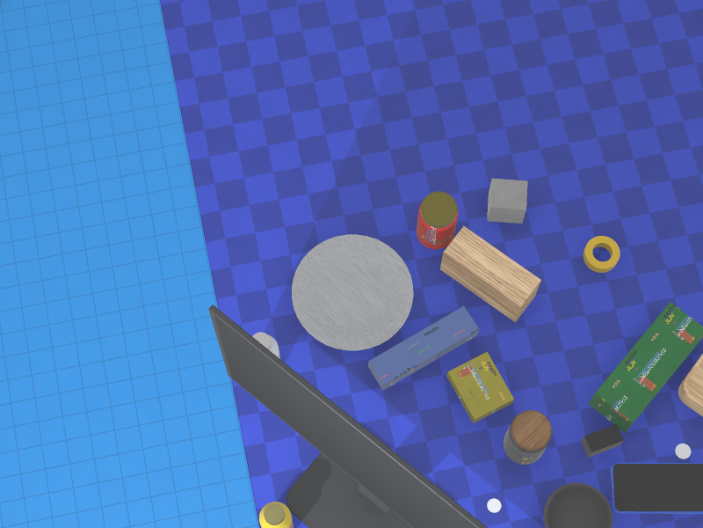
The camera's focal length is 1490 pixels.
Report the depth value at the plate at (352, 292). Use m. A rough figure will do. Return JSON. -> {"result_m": 2.4}
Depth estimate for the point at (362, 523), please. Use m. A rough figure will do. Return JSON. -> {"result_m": 2.3}
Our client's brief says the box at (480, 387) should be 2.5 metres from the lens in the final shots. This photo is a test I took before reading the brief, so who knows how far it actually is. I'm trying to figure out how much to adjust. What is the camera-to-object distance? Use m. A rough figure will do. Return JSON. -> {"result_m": 2.3}
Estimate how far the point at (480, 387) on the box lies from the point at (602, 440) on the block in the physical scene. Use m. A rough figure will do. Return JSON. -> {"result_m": 0.2}
